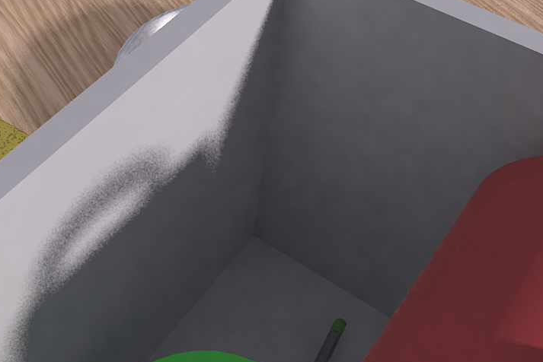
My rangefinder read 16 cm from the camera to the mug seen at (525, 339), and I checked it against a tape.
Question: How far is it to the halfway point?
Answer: 8 cm

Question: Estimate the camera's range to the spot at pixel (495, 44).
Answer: about 21.6 cm

